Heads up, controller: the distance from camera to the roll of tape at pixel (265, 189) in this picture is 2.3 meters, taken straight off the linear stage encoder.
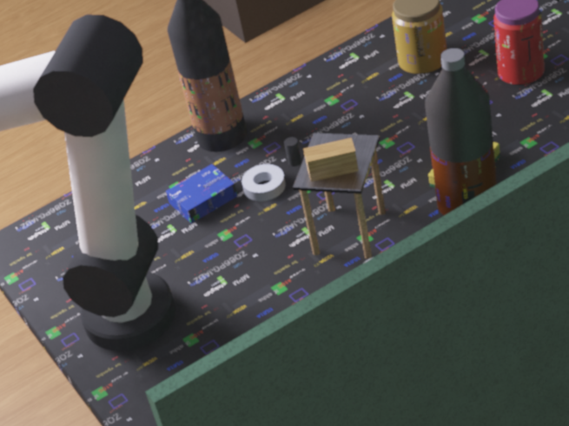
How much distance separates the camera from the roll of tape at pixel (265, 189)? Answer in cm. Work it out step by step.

Distance from the camera: about 230.0 cm (from the question)
So the depth is 230.0 cm.
